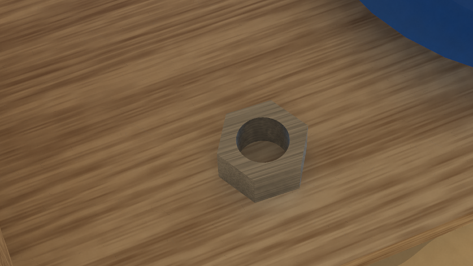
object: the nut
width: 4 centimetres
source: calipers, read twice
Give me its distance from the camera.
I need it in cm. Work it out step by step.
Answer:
Actual size ≈ 4.0 cm (given)
Opposite edges: (219, 143), (304, 158)
Size in the image = √((304 - 219)² + (158 - 143)²) = 86 px
Focal length ≈ 1010 px
Depth = focal length × actual size / size in the image = 1010 × 4.0 / 86 = 47.0 cm
